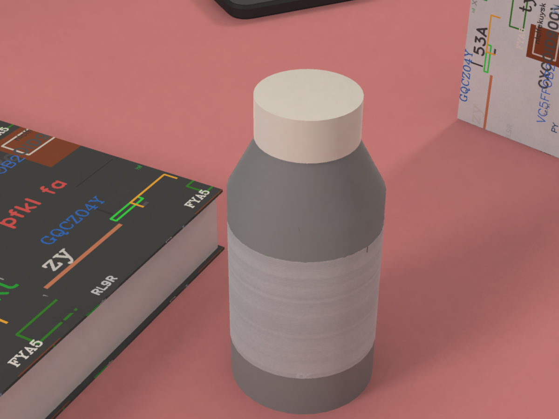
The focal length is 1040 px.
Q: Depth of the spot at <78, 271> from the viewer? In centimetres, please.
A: 33.4
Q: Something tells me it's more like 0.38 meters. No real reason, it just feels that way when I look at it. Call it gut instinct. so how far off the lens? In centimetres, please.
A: 33.4
